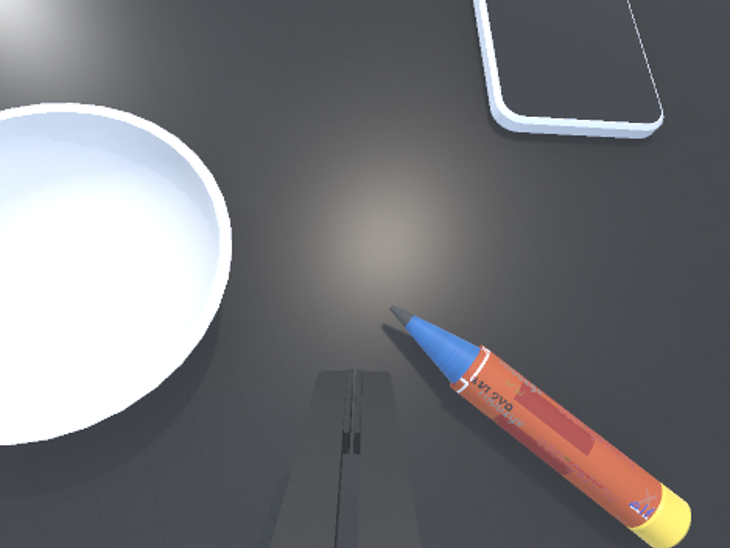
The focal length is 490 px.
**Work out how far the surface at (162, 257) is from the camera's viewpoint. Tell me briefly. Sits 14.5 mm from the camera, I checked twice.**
I think there's been a mix-up: it looks like 14.5 centimetres, not 14.5 mm.

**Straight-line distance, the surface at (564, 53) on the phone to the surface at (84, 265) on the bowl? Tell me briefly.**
18.6 centimetres or so.

